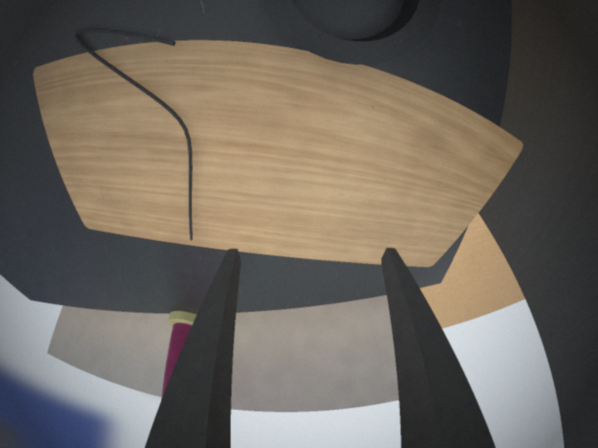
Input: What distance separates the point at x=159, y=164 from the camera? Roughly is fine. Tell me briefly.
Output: Maybe 19 cm.
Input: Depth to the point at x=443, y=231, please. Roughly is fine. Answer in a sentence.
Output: Its depth is about 27 cm.
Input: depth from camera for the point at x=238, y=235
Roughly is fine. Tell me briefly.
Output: 26 cm, roughly.
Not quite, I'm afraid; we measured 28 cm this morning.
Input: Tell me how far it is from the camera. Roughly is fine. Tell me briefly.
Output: Depth: 28 cm.
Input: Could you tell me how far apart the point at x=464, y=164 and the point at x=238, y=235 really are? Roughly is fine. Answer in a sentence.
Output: It comes to 27 cm.
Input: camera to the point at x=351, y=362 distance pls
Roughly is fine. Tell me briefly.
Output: 50 cm.
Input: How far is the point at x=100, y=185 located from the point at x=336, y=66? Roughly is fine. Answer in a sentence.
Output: It comes to 27 cm.
